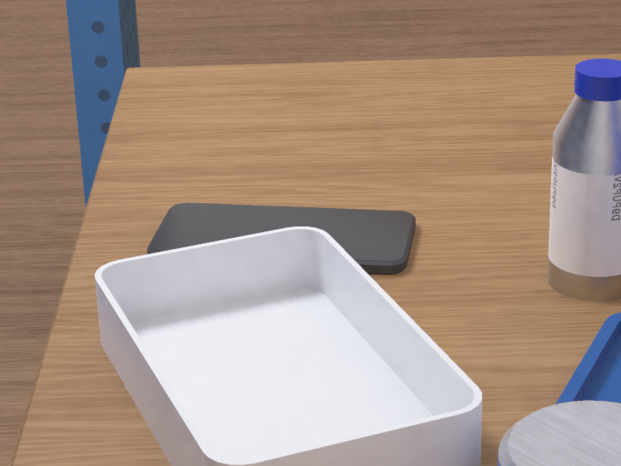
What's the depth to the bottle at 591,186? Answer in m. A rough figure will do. 0.85 m
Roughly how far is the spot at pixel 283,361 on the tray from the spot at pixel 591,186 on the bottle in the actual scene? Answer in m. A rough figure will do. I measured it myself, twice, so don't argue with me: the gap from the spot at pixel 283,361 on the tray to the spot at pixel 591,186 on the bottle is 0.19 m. 0.19 m
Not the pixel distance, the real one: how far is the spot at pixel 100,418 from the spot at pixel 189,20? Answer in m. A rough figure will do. 2.78 m
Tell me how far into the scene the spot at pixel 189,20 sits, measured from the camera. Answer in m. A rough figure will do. 3.52 m
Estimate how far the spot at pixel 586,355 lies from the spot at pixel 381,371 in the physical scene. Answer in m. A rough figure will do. 0.1 m
